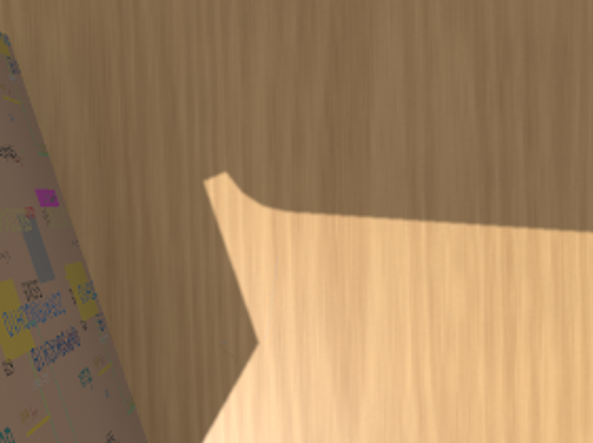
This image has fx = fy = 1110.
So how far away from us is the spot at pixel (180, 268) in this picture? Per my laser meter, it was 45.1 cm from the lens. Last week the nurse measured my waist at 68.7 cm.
45.1 cm

